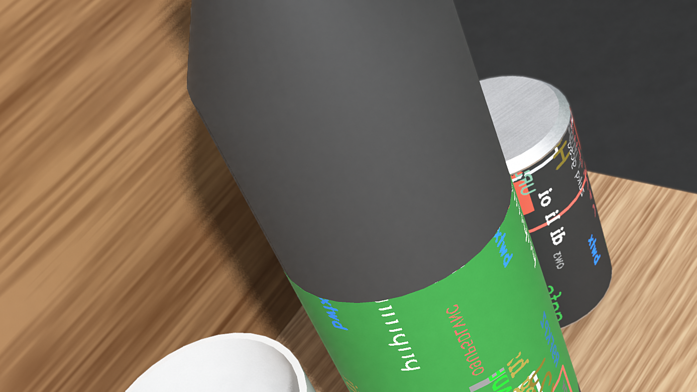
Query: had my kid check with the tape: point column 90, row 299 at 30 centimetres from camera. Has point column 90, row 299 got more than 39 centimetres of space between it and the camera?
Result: No.
